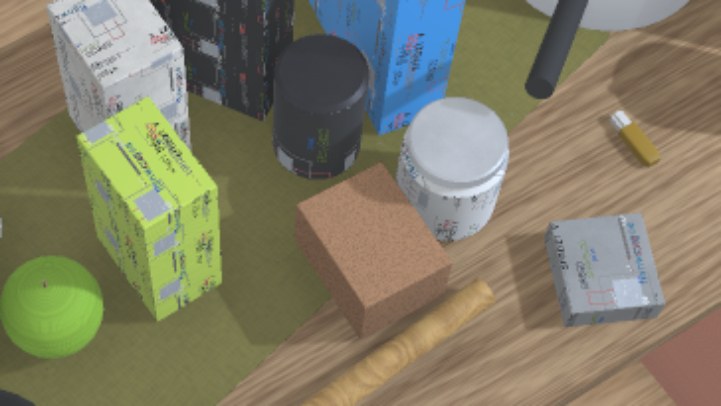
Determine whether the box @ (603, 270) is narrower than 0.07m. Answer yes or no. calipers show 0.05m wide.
Yes.
